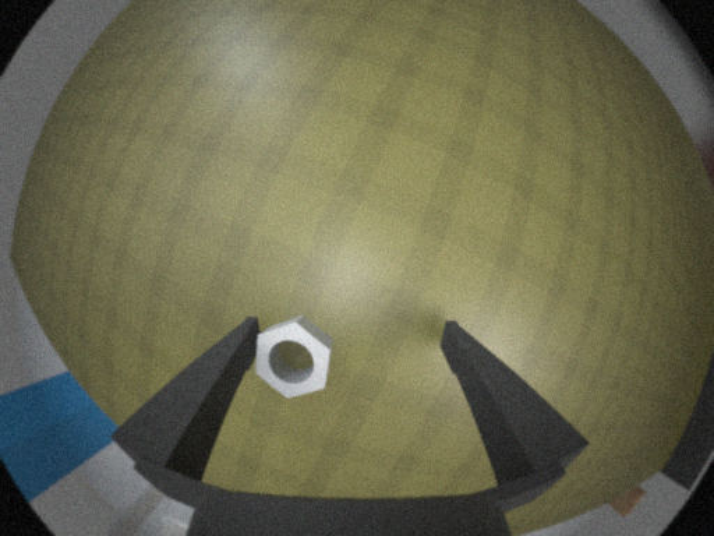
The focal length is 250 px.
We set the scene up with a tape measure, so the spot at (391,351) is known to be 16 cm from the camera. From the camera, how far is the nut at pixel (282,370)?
That's 14.8 cm.

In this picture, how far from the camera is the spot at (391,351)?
The answer is 16 cm.

